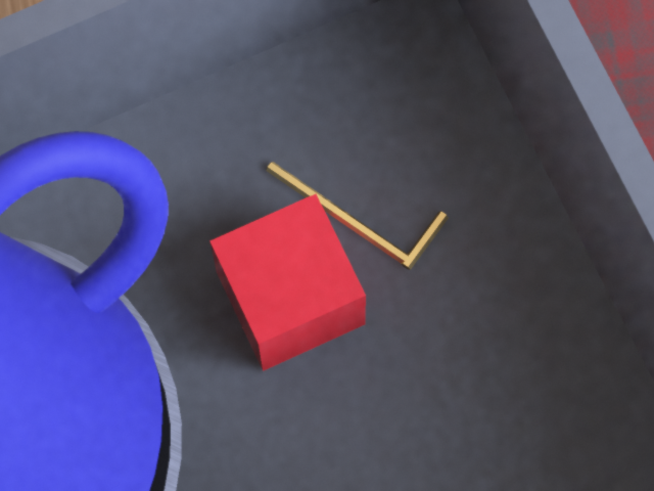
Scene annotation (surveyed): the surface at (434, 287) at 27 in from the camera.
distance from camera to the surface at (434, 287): 27 in
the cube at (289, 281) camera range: 26 in
